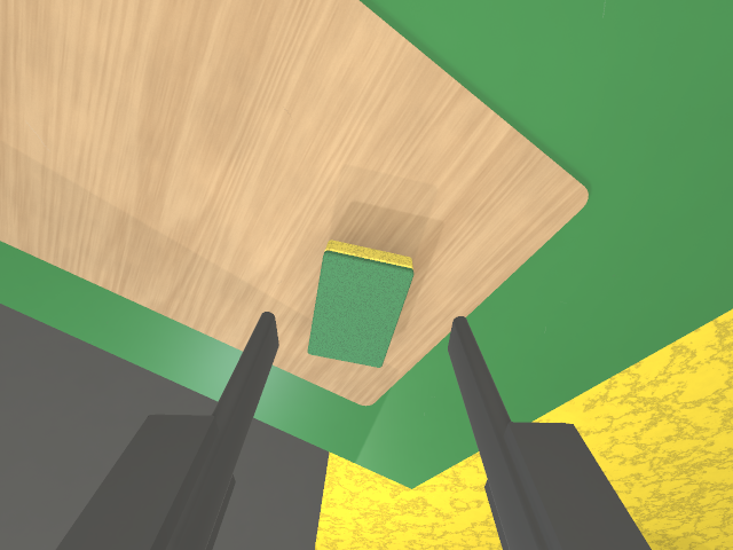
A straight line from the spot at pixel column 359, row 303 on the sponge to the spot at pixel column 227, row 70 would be 17.9 cm long.
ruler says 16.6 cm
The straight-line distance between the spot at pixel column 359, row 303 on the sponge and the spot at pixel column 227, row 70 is 16.6 cm.
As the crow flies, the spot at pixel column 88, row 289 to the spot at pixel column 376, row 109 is 28.3 cm.
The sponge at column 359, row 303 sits 23.6 cm from the camera.
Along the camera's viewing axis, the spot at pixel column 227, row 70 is 18.3 cm out.
